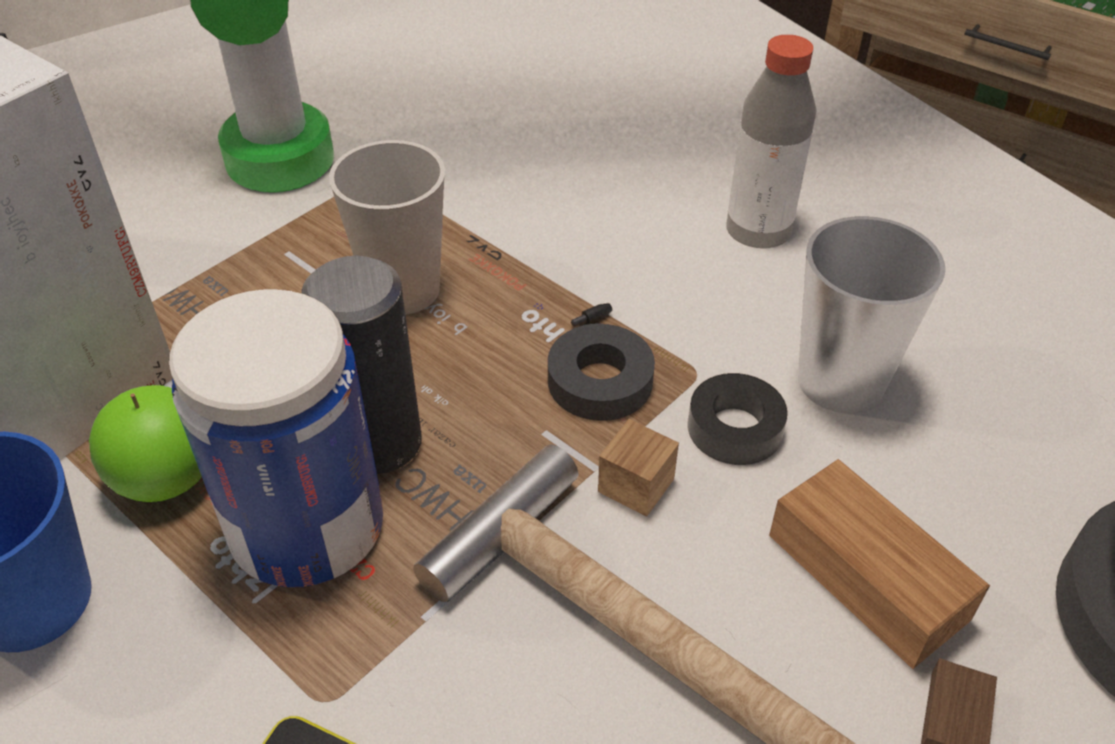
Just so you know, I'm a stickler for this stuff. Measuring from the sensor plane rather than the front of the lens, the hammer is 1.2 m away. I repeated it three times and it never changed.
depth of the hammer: 1.2 m.
